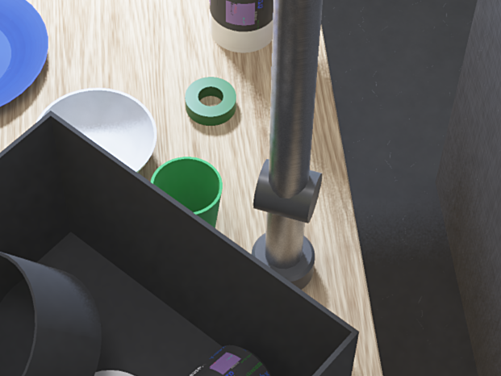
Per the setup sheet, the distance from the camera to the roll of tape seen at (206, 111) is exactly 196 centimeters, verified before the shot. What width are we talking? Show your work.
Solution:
Depth ≈ 196.0 cm, as given
Opposite edges: (185, 101), (235, 101)
Size in the image = 235 − 185 = 50 px
Focal length ≈ 1290 px
True size = depth × size in the image ÷ focal length = 196.0 × 50 ÷ 1290 = 7.6 cm
